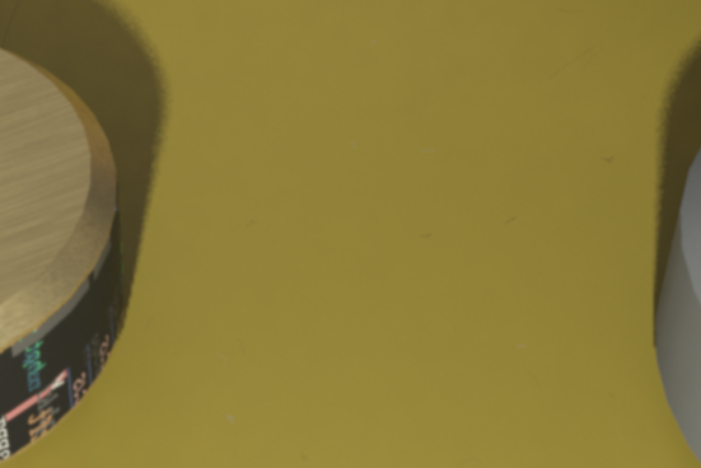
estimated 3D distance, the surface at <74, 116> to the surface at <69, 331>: 4 cm
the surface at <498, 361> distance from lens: 33.3 cm
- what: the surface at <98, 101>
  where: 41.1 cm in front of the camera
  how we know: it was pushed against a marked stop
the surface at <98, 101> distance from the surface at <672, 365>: 13.8 cm
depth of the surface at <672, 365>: 34.9 cm
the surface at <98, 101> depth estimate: 41.1 cm
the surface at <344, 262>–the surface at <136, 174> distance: 4.9 cm
